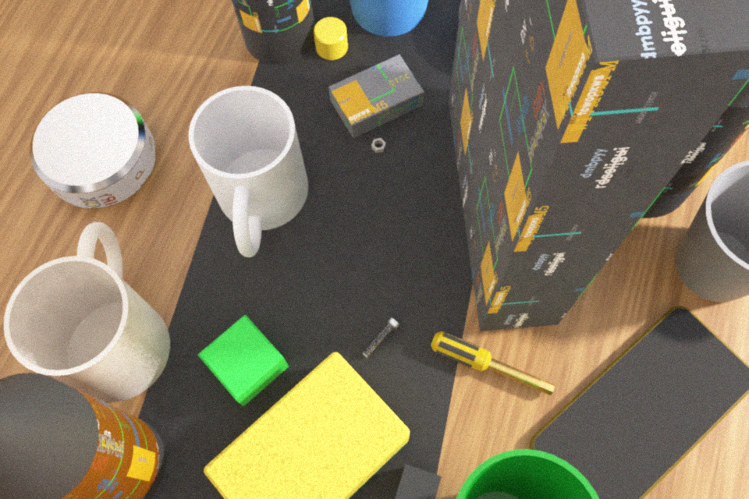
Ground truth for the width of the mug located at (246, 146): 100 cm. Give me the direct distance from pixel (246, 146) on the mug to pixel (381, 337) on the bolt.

17.9 cm

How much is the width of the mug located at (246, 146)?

100 cm can't be right. It looks like about 6.6 cm.

